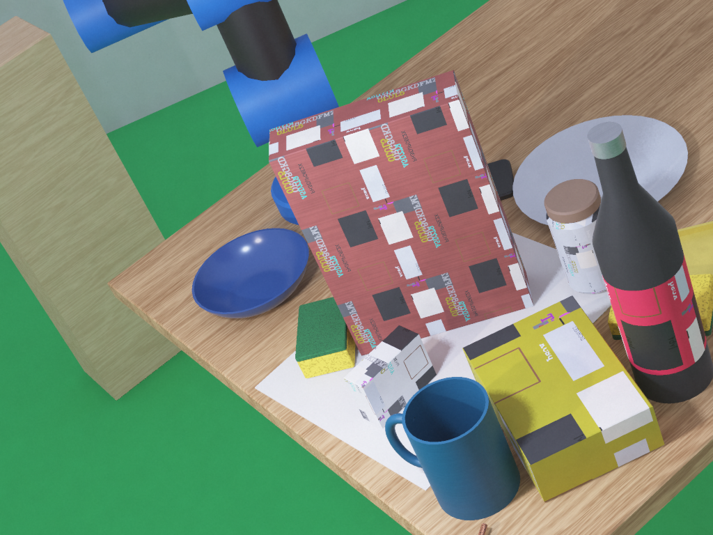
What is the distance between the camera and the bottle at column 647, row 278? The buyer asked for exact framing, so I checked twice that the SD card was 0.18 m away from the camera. about 1.26 m
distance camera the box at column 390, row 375 about 1.45 m
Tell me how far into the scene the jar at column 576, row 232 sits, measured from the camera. about 1.45 m
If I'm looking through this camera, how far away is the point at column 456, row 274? about 1.49 m
